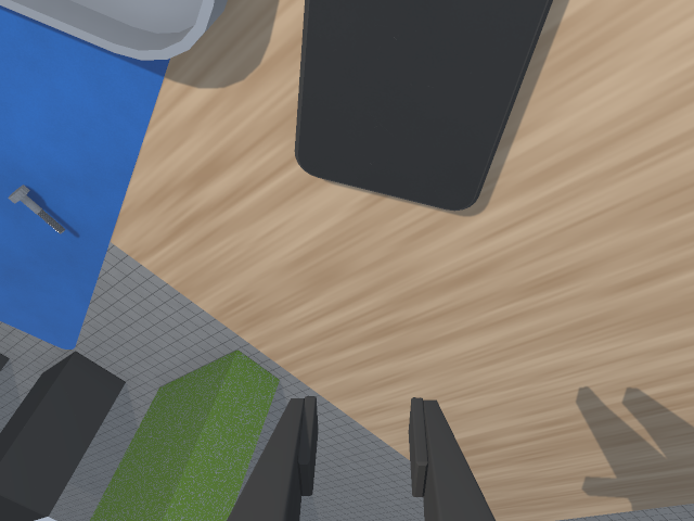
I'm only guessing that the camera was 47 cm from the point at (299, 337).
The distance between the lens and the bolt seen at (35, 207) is 29.7 cm.
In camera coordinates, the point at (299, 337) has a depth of 33.5 cm.
